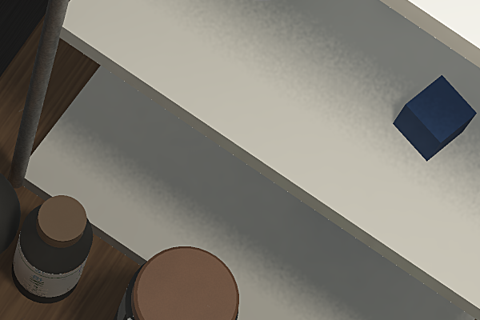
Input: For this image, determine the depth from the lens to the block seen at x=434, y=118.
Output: 1.169 metres
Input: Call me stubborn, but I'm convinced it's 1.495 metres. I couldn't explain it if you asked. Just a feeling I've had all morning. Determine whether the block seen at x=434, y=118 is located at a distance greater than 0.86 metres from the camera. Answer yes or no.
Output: yes
